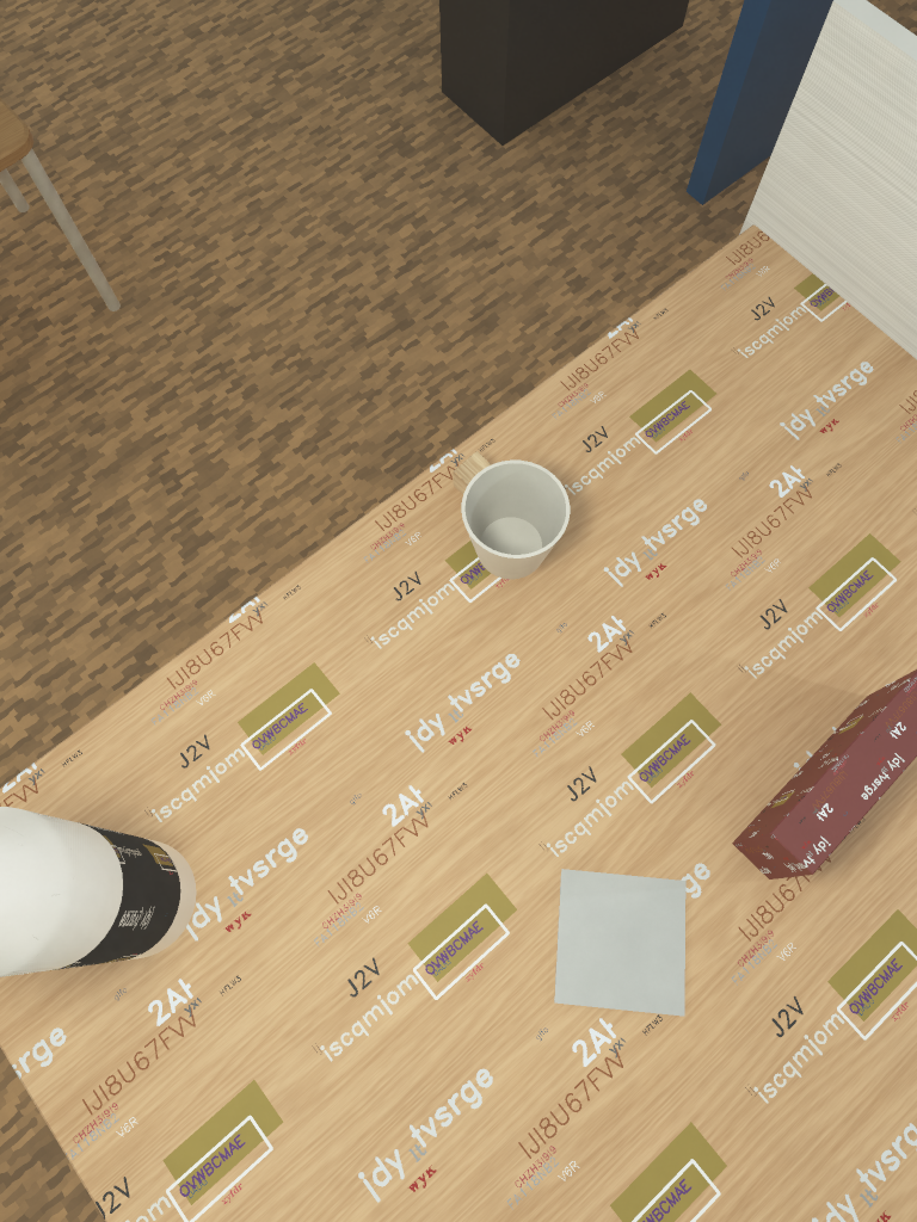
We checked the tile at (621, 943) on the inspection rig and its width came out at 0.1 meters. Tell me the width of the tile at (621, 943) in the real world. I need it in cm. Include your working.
Physical size ~ 10.0 cm, as given
Answer: 10.0 cm
